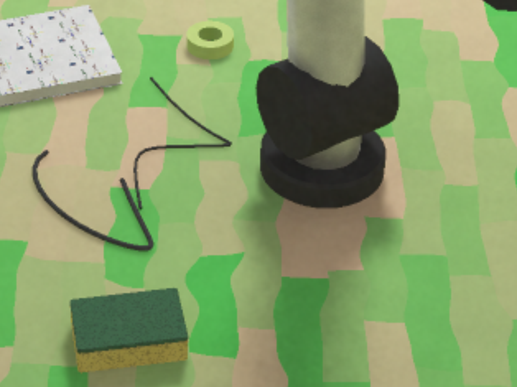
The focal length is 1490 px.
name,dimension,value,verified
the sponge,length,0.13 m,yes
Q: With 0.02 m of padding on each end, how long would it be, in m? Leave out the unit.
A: 0.17
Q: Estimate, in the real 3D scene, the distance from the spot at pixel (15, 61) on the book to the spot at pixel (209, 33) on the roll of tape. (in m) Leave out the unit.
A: 0.3
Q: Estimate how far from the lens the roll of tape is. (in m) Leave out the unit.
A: 2.24
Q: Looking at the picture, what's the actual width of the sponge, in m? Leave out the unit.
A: 0.09
